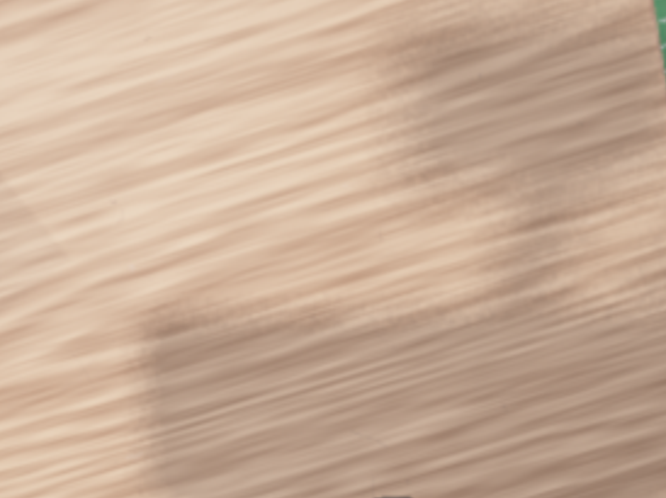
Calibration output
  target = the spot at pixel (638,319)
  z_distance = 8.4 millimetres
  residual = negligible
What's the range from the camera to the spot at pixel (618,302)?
Around 298 millimetres.
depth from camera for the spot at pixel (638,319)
Roughly 300 millimetres. The 8.4 millimetres figure must have the wrong number or unit.
